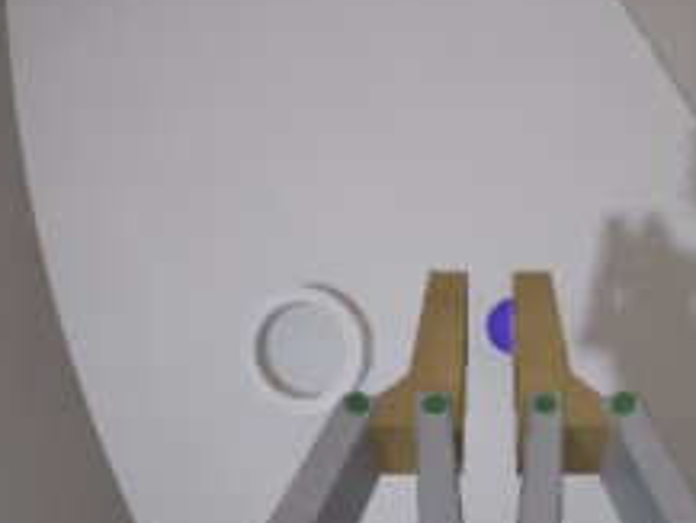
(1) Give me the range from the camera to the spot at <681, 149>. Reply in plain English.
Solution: The spot at <681, 149> sits about 45.8 centimetres away.
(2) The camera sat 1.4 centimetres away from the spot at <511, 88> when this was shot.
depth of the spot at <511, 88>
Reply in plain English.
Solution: 1.4 centimetres can't be right. It looks like about 49.9 centimetres.
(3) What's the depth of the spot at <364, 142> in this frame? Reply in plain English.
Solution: 52.4 centimetres, roughly.
